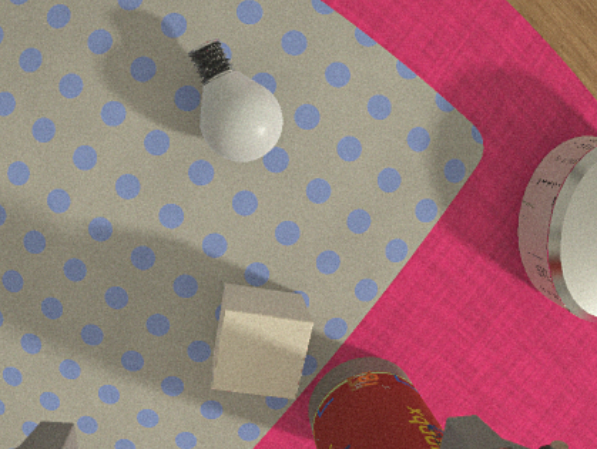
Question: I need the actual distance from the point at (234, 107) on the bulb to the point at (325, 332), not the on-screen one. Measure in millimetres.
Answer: About 110 millimeters.

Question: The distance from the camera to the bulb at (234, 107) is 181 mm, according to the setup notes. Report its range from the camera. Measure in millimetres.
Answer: 181 millimeters.

